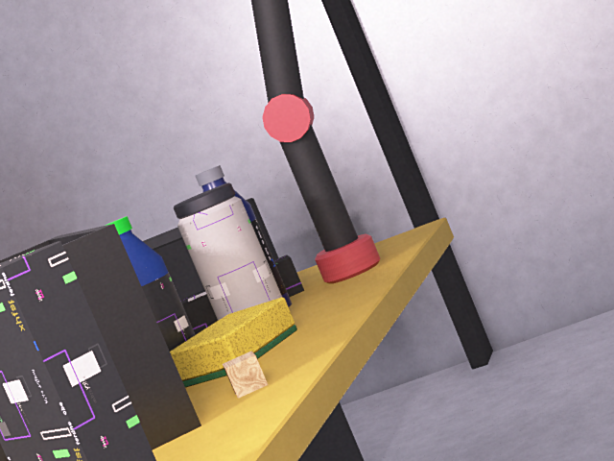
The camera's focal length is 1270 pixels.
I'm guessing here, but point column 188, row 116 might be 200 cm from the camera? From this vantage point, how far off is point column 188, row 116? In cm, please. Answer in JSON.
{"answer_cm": 407.4}

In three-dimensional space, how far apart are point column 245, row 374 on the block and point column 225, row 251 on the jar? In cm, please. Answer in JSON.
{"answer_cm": 26.2}

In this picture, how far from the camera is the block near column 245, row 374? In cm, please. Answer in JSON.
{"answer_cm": 102.7}

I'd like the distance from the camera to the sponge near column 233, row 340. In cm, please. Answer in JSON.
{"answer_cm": 113.9}

